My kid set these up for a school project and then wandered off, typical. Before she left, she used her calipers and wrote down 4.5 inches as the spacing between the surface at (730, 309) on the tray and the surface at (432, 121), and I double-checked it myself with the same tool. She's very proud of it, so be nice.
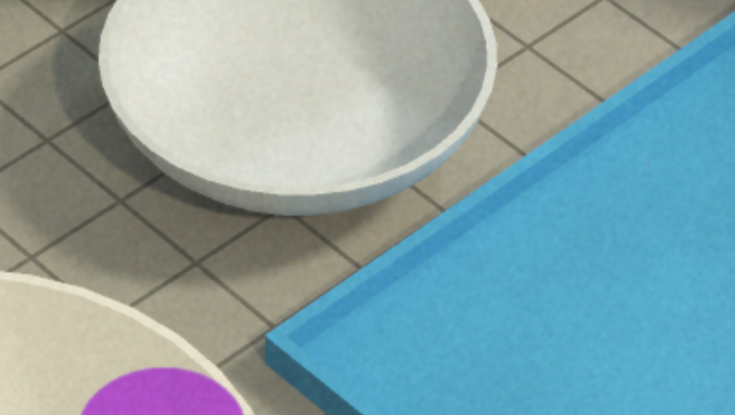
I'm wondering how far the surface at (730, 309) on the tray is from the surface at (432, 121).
4.5 inches
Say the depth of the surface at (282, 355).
The depth is 39.1 inches.
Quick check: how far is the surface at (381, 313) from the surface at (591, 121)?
It comes to 3.9 inches.
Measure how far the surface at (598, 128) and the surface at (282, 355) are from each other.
Straight line: 5.4 inches.
